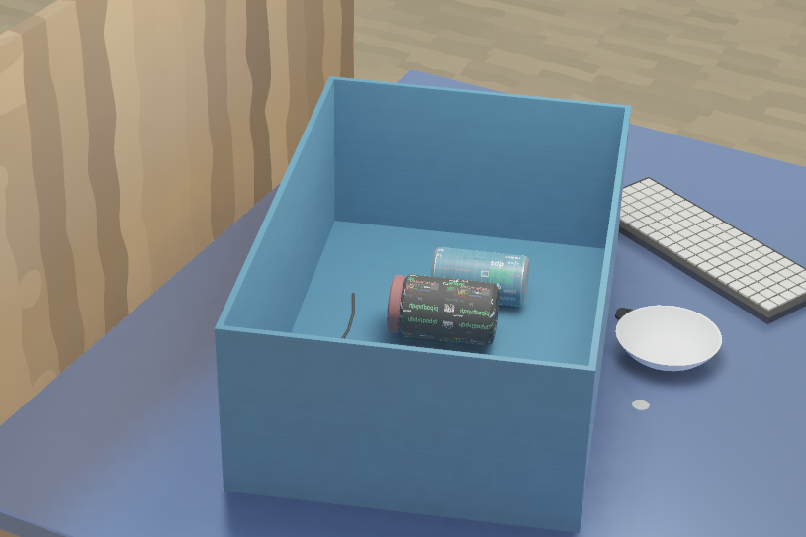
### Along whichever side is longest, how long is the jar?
About 0.14 m.

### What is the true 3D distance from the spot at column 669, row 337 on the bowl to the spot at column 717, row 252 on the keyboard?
Roughly 0.21 m.

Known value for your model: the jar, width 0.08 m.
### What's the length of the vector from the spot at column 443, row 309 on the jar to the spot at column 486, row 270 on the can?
Straight line: 0.12 m.

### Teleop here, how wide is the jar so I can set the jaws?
0.08 m

